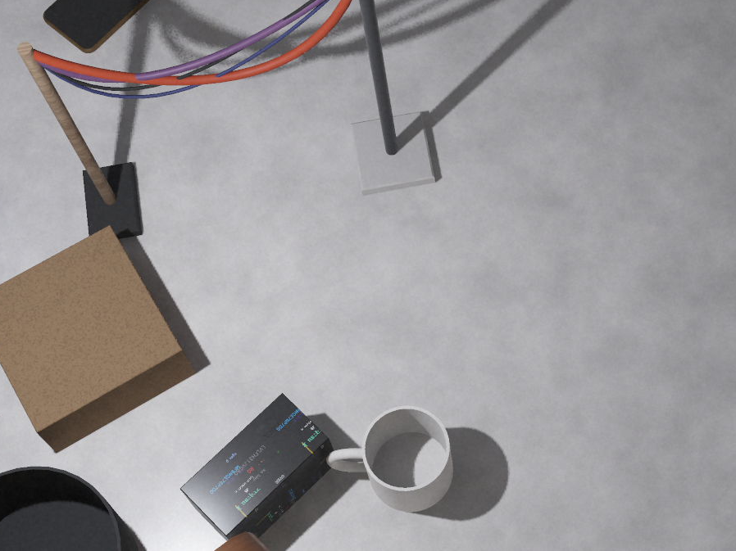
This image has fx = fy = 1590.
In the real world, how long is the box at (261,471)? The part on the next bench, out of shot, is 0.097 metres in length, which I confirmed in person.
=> Approximately 0.13 metres.
